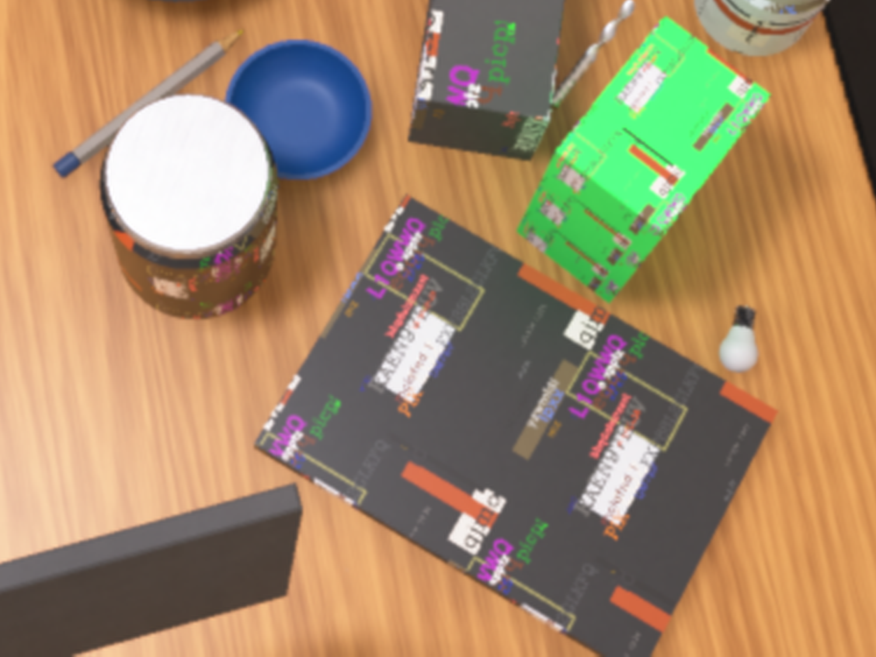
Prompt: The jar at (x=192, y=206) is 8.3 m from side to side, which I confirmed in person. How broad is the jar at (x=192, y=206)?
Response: About 8.3 centimetres, going by the photo. Is 8.3 m a typo?

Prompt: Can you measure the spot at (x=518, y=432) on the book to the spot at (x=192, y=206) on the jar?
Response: approx 23 centimetres

